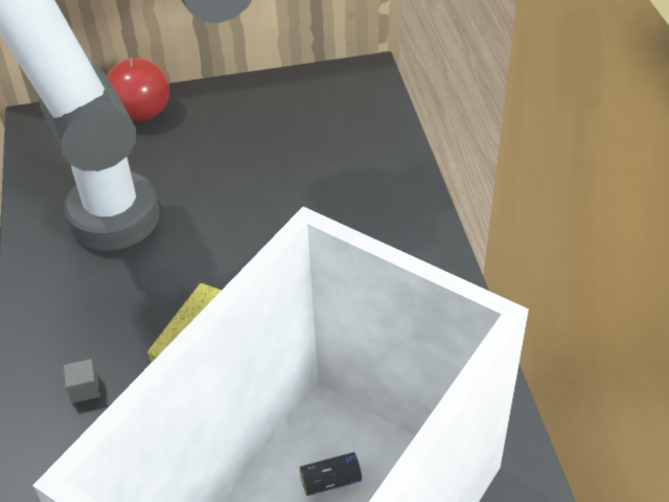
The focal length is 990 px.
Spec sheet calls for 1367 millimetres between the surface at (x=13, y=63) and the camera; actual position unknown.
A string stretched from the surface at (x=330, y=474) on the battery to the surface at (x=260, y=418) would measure 77 millimetres.
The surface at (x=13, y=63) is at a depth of 1209 millimetres.
